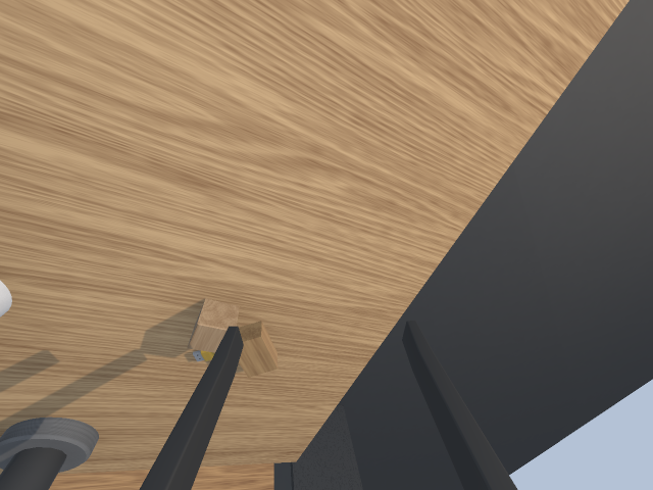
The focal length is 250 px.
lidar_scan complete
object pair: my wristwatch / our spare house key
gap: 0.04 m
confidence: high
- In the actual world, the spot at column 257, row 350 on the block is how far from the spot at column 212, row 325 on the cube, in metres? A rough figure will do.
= 0.06
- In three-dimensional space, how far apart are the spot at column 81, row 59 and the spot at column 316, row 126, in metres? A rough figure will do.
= 0.14
